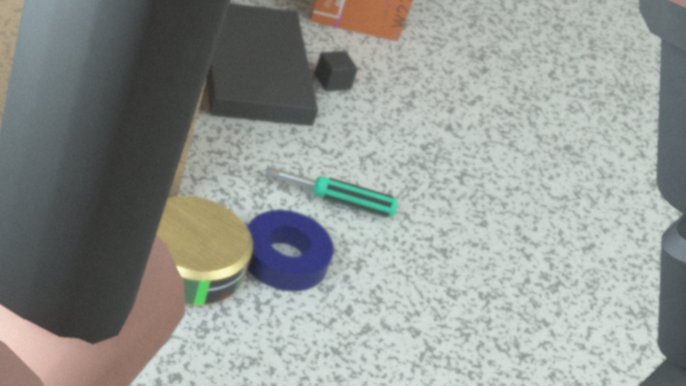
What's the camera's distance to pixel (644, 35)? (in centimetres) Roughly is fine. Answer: 139
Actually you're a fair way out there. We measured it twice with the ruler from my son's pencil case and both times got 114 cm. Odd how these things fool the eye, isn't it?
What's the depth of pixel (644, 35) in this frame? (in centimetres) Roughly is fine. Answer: 114
